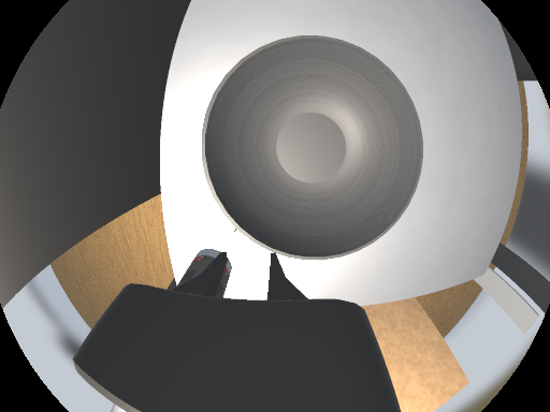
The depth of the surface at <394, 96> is 10.2 centimetres.
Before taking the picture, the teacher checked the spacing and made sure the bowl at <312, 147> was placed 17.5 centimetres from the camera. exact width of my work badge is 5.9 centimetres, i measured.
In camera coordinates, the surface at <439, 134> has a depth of 16.6 centimetres.
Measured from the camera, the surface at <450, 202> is 19.8 centimetres away.
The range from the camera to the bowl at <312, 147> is 17.5 centimetres.
